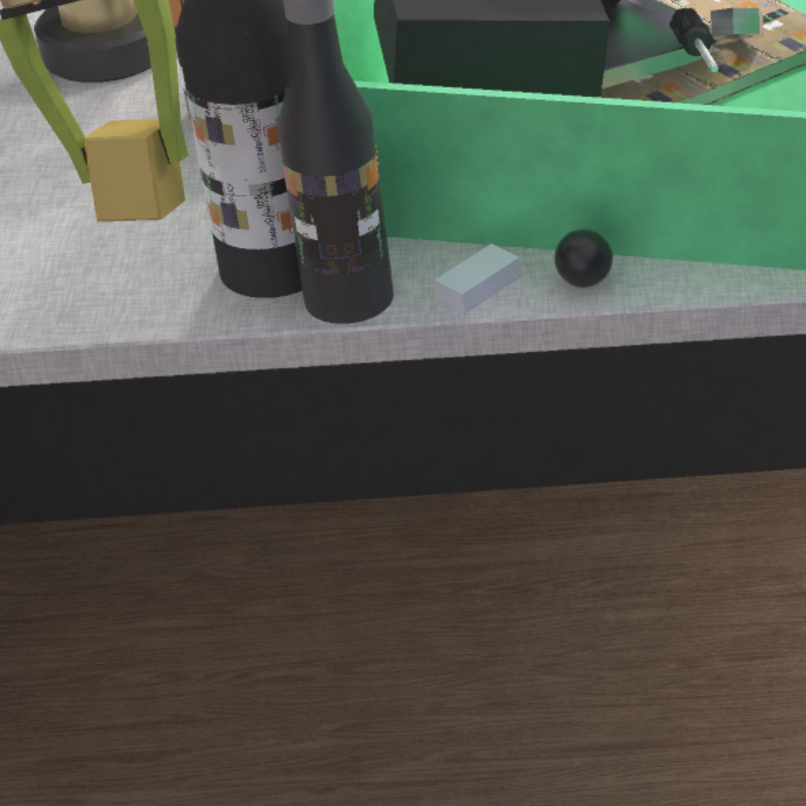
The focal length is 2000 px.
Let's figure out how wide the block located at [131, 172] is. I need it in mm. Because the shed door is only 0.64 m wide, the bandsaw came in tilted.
Roughly 51 mm
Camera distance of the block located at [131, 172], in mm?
Roughly 1159 mm
